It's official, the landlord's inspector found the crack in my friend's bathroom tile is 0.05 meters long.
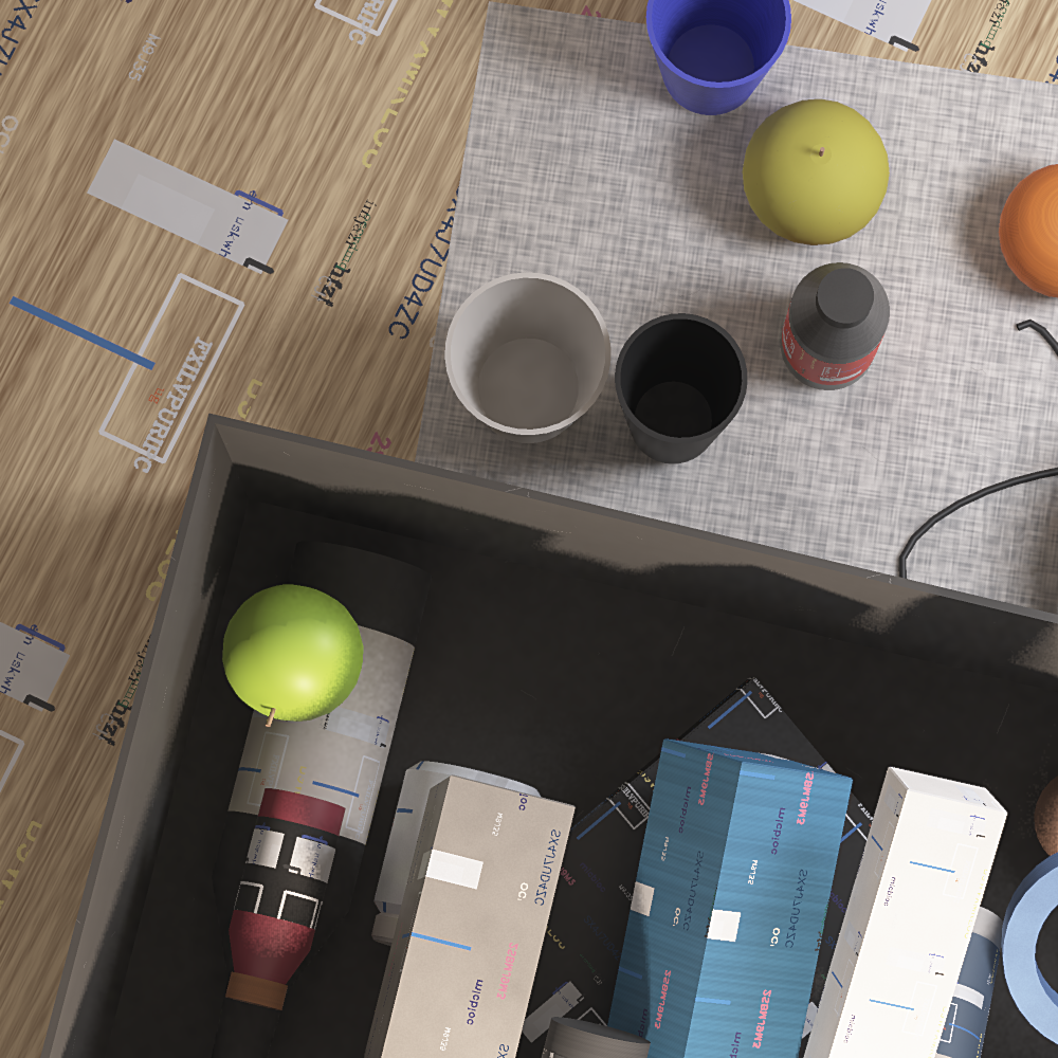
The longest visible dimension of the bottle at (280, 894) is 0.11 meters.
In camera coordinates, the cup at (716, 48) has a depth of 2.05 meters.
